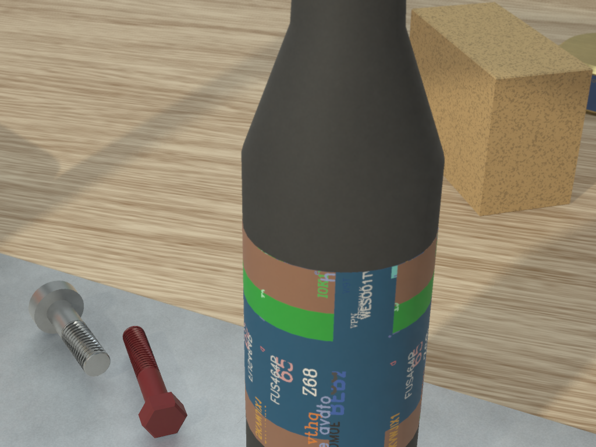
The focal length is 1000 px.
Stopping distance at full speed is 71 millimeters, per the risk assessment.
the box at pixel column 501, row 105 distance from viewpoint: 528 millimeters
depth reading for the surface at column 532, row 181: 559 millimeters
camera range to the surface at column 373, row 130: 267 millimeters
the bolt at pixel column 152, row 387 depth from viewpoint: 395 millimeters
